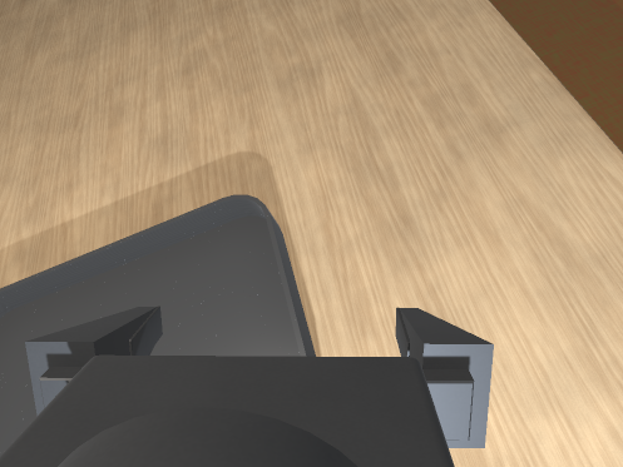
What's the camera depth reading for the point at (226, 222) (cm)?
Roughly 42.1 centimeters from the viewpoint.
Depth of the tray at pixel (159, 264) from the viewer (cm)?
About 42 centimeters from the camera.
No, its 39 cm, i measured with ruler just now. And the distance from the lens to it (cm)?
Based on your figure, 39 centimeters.
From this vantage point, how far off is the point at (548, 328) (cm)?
The camera is 28 centimeters from the point at (548, 328).
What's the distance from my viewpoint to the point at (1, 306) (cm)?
It's 40.4 centimeters away.
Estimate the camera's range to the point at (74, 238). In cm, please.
The depth is 43.9 centimeters.
